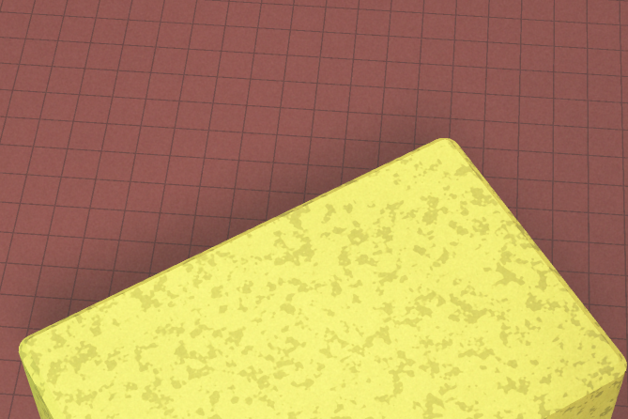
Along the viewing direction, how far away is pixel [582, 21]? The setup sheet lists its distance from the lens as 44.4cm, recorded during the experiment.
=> 44.4cm.
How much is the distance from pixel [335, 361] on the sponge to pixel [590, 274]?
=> 8.8cm.
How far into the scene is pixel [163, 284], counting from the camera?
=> 35.1cm.
